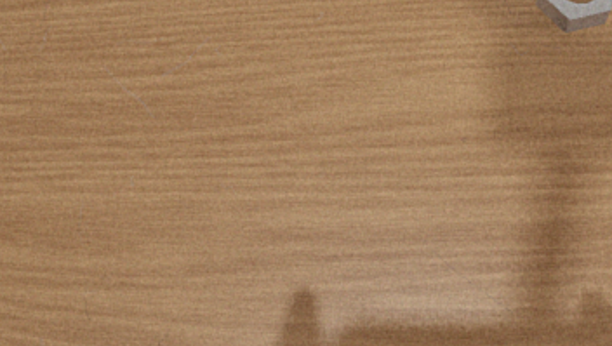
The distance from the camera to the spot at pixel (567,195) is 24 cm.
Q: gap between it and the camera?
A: 24 cm
